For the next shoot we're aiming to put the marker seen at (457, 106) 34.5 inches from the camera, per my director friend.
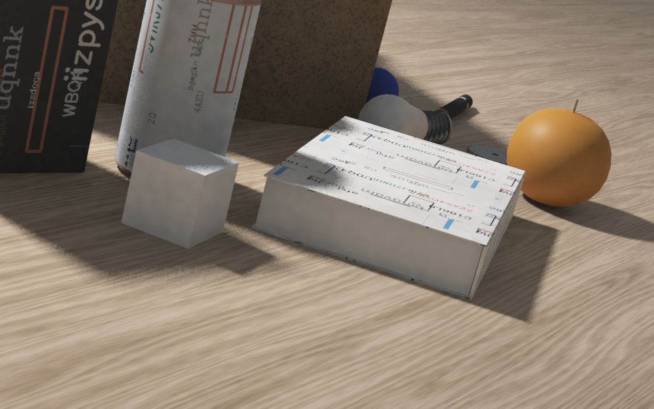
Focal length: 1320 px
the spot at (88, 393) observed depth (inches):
20.6
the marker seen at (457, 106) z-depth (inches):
45.7
